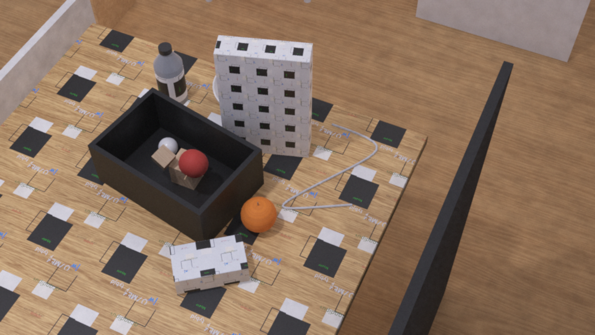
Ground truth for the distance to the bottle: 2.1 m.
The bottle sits 2.1 m from the camera.
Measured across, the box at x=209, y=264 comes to 0.1 m.
